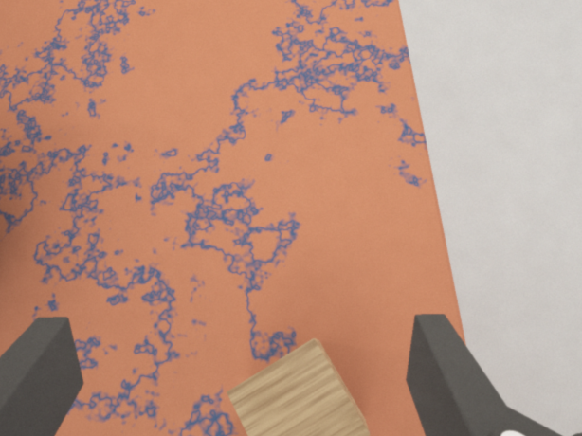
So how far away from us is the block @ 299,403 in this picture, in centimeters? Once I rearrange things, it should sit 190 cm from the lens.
16.3 cm.

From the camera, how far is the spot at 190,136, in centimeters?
24.4 cm.

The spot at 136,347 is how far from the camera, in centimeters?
21.4 cm.

